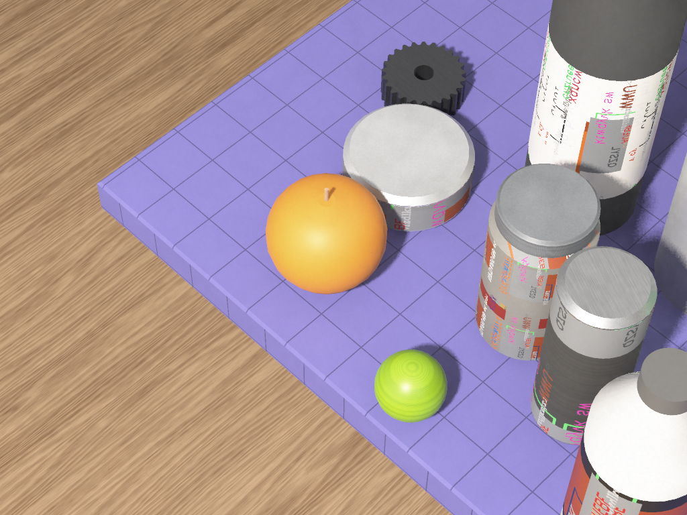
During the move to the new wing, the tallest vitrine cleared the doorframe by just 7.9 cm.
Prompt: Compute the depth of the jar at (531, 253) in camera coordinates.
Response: Approx. 84.6 cm

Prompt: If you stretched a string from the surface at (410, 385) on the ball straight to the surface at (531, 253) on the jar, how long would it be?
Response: Approx. 10.5 cm

